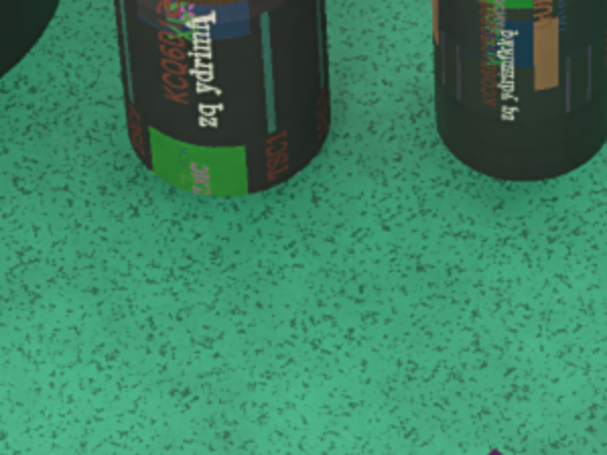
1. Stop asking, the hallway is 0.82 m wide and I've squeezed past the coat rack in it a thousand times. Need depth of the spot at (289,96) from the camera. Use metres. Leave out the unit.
2.03
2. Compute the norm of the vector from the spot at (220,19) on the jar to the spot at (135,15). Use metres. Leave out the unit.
0.04
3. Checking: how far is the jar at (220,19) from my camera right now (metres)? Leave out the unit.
1.98
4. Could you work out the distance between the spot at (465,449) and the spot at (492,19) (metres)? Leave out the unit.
0.17
